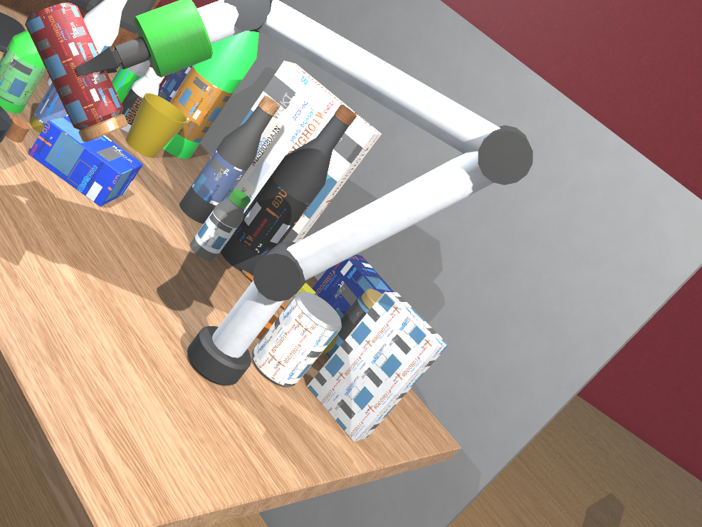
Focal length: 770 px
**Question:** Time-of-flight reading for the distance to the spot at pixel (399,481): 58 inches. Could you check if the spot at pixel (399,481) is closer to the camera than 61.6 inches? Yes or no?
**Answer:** Yes

